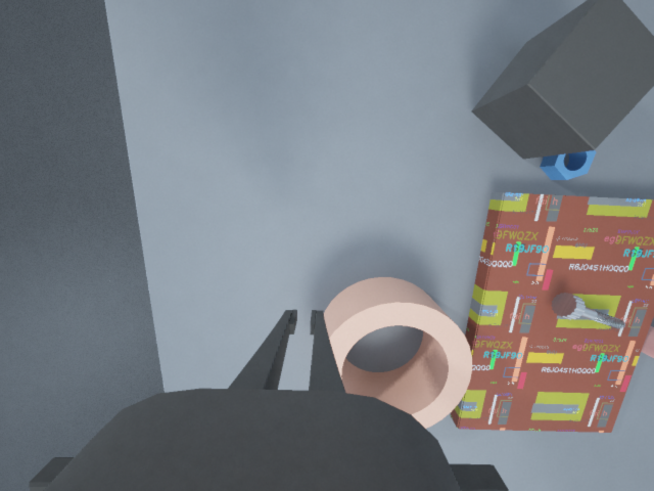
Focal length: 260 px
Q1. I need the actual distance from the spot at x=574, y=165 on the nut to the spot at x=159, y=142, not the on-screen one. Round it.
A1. 31 centimetres

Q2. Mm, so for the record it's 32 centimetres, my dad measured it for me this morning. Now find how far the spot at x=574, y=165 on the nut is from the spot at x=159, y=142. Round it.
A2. 32 centimetres

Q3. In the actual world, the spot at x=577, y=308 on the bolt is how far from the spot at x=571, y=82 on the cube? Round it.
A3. 16 centimetres

